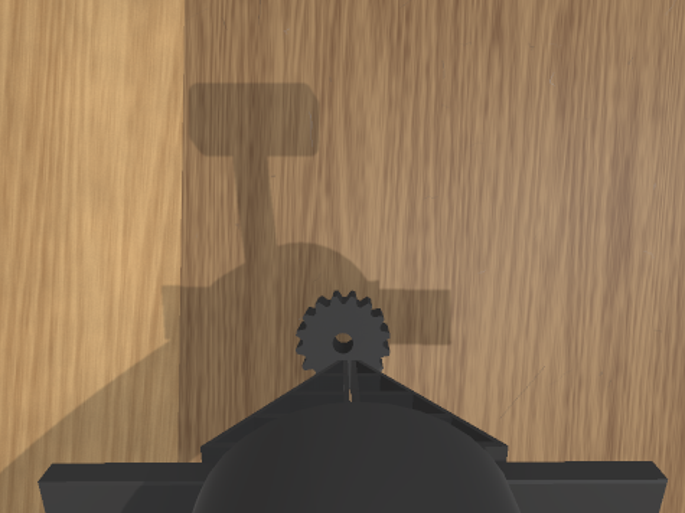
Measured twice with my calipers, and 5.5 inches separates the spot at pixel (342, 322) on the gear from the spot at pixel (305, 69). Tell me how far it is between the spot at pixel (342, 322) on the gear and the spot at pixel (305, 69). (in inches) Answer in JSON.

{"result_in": 5.5}

